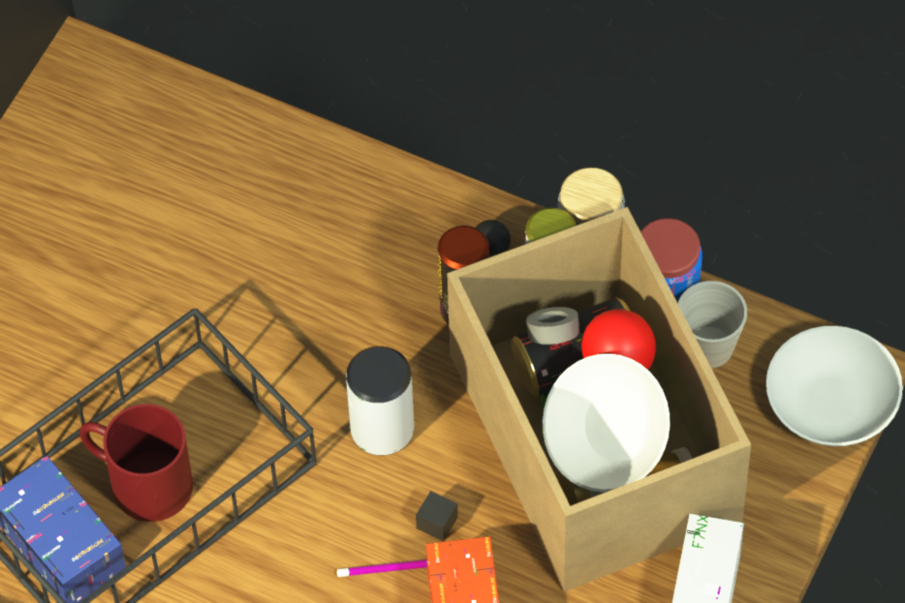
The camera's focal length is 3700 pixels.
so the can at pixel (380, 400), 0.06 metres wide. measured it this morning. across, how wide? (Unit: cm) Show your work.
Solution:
True size ≈ 6.0 cm (your figure)
So the width is 6.0 cm.
